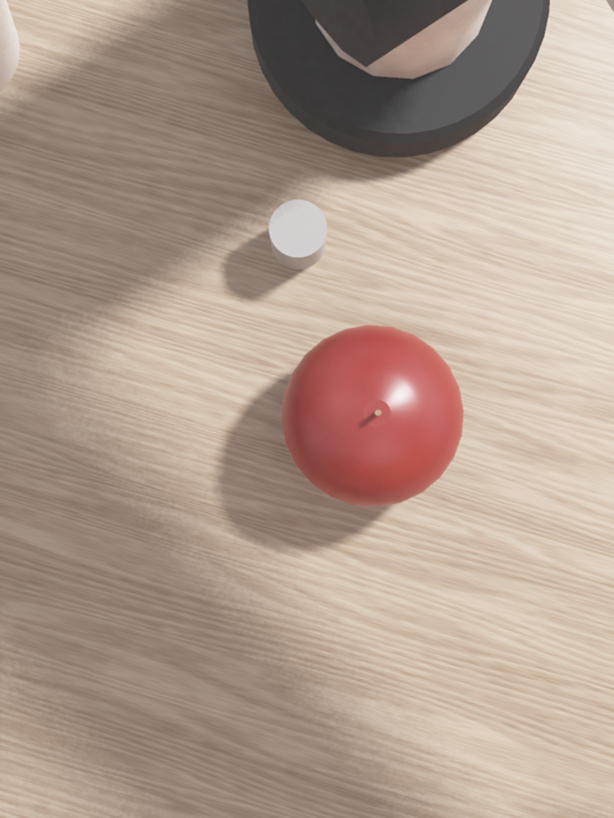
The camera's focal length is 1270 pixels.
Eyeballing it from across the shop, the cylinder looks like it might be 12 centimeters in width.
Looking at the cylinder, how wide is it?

About 2.6 centimeters.

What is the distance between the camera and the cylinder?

About 59.2 centimeters.

